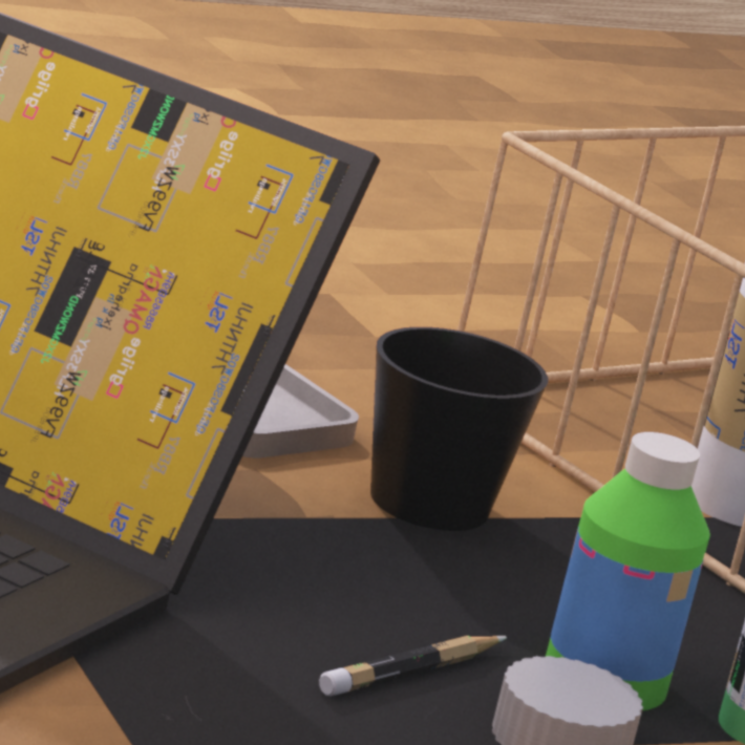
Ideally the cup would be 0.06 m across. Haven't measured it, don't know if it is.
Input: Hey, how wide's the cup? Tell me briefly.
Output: The cup has a width of 0.07 m.
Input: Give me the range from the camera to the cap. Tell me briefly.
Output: The scene depth at the cap is 1.22 m.
